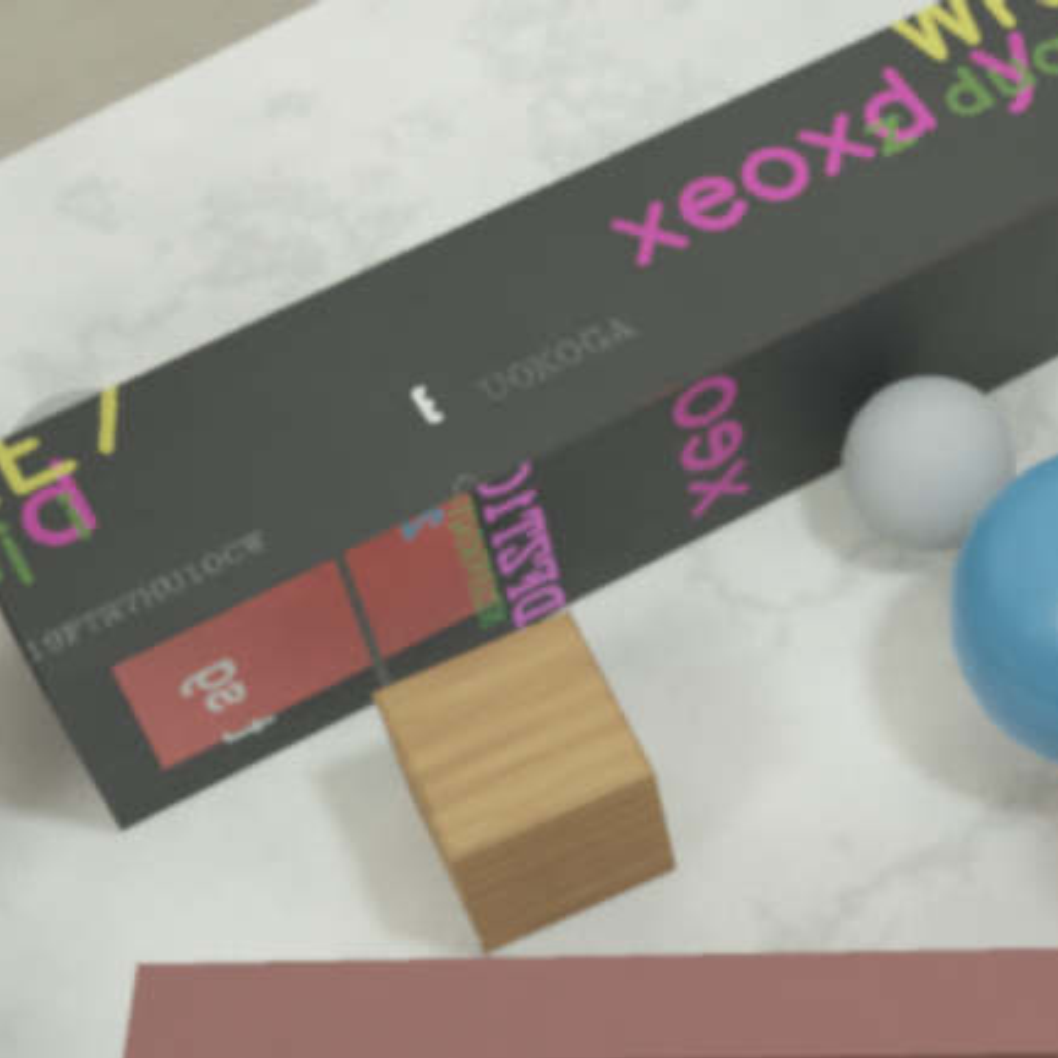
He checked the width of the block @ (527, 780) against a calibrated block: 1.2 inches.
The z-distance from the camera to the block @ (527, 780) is 15.3 inches.
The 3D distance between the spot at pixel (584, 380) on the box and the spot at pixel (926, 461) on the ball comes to 2 inches.
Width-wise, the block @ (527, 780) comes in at 1.2 inches.
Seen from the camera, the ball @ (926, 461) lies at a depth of 16.6 inches.
